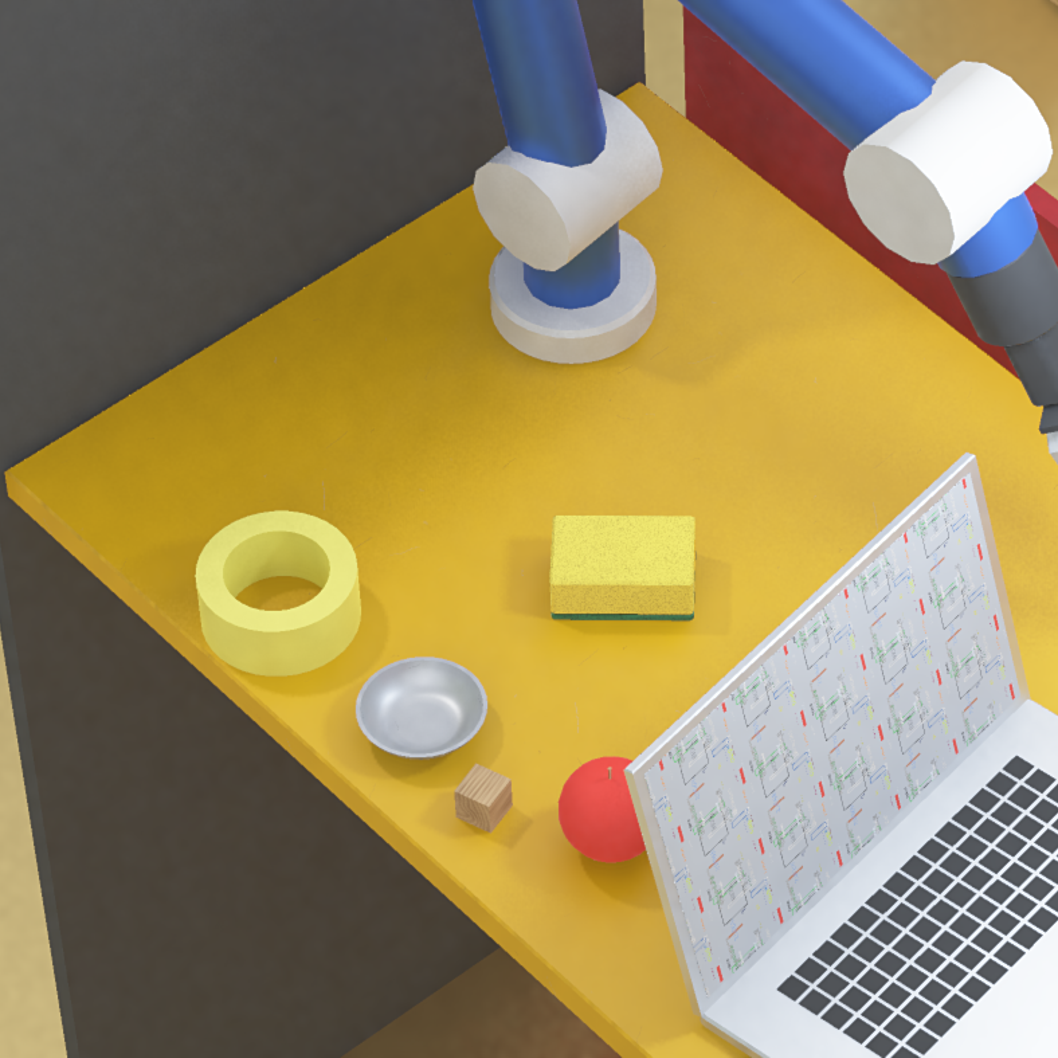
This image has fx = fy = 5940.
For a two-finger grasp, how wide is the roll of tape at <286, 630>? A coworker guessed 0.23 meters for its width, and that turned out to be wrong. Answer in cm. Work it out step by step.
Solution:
Depth ≈ 418.1 cm
Opposite edges: (200, 602), (357, 584)
Apparent size = sqrt((357 - 200)^2 + (602 - 584)^2) = 158 px
Physical size = depth * apparent size / focal length = 418.1 * 158 / 5940 = 11.1 cm
